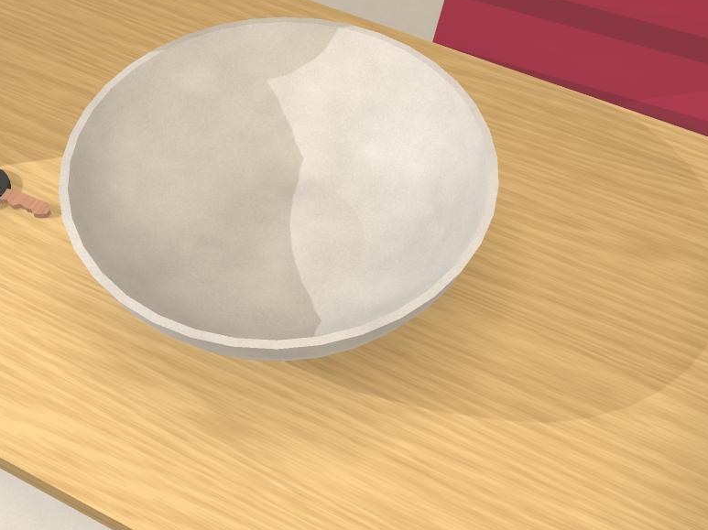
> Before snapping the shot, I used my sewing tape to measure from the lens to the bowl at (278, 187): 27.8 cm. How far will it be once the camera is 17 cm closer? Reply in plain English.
That comes to 10.8 cm.
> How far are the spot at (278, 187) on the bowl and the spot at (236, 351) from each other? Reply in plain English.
In the real scene, the spot at (278, 187) on the bowl and the spot at (236, 351) are separated by 8.4 cm, point to point.
